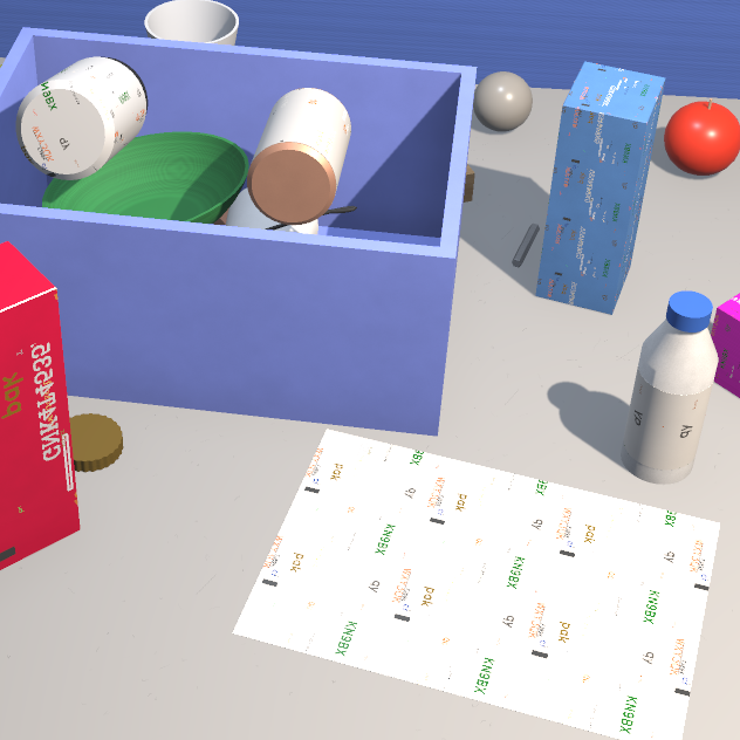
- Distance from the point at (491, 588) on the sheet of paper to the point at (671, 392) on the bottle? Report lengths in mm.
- 188 mm
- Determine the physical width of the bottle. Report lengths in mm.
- 53 mm
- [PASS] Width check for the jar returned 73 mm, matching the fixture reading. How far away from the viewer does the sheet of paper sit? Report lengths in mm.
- 1120 mm
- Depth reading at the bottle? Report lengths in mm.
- 1143 mm
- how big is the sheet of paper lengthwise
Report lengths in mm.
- 294 mm
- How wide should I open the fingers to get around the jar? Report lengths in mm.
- 73 mm
